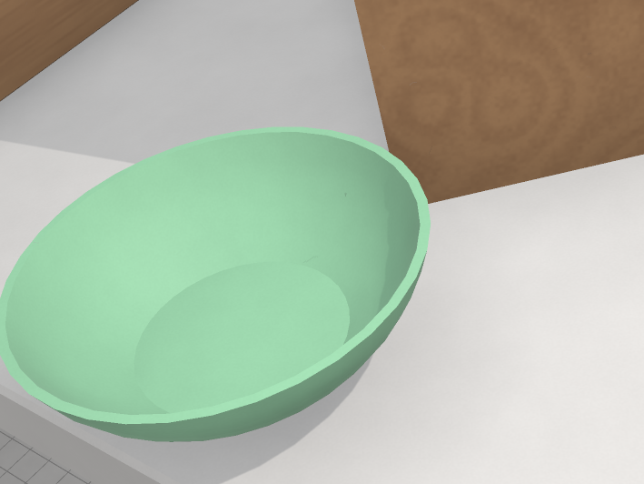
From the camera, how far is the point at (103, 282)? Approximately 34.7 cm.
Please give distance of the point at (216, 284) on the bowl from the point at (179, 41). Roughly 19.7 cm.
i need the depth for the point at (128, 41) 52.6 cm.
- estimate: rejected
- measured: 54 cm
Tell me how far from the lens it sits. It's 54 cm.
